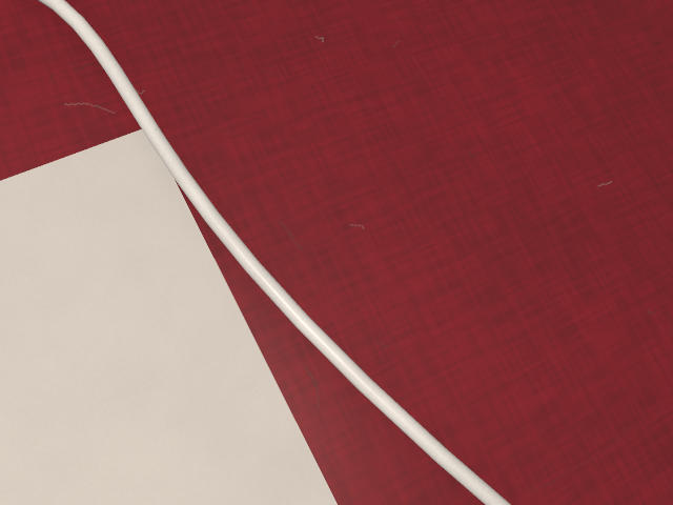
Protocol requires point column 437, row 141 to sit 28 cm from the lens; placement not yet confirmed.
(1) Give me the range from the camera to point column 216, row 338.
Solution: 19.2 cm
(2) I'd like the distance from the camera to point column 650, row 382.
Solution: 21.6 cm
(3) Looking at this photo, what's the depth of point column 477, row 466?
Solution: 19.6 cm
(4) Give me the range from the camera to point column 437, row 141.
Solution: 22.9 cm
